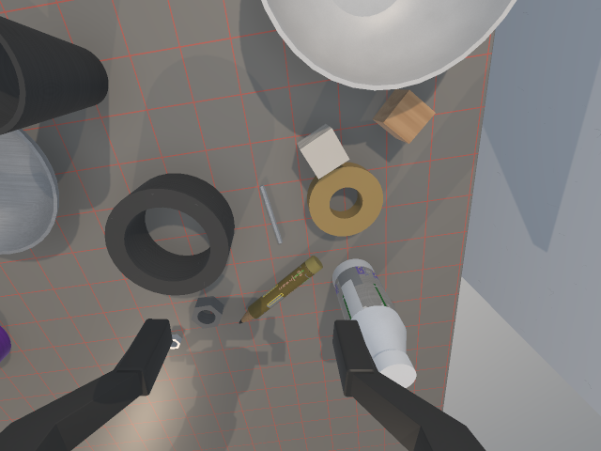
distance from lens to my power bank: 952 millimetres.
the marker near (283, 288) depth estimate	328 millimetres.
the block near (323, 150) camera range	253 millimetres.
